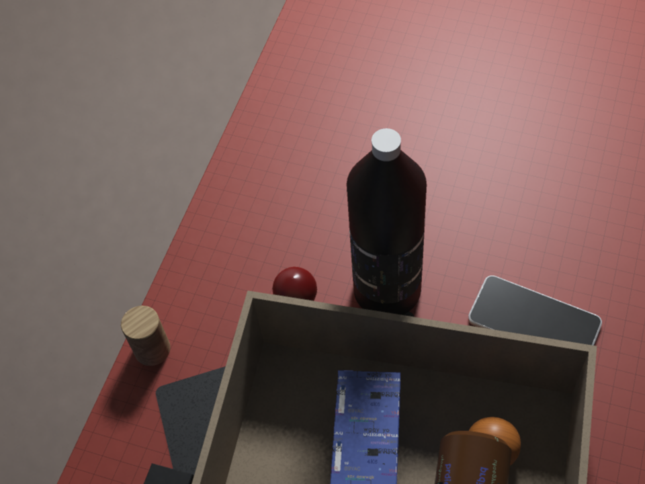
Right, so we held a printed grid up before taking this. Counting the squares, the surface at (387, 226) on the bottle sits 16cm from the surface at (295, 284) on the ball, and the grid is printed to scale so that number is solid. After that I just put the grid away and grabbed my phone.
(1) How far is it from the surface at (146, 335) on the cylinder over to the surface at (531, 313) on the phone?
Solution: 38.3cm
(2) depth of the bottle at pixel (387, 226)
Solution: 85.8cm
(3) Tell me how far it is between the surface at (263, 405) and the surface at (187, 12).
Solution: 151.4cm
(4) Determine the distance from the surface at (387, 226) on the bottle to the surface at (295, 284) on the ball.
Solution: 16cm
